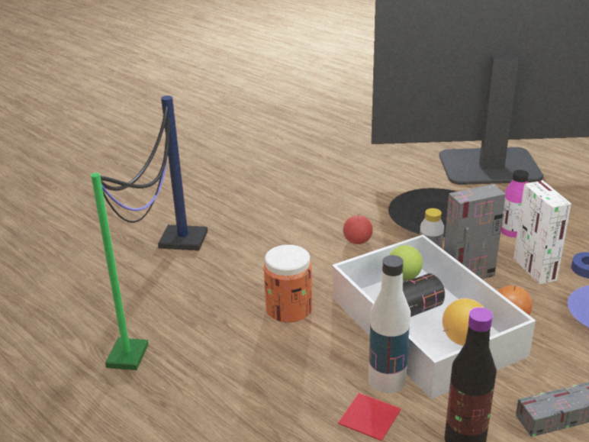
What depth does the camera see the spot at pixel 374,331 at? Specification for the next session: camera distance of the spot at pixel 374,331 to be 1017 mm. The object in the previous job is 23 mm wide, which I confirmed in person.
1175 mm
